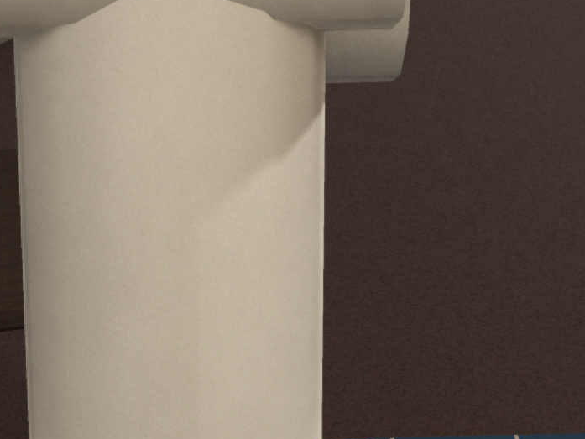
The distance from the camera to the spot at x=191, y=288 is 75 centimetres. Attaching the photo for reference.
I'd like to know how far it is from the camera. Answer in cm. 75 centimetres.
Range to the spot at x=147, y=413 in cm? 76.5 centimetres.
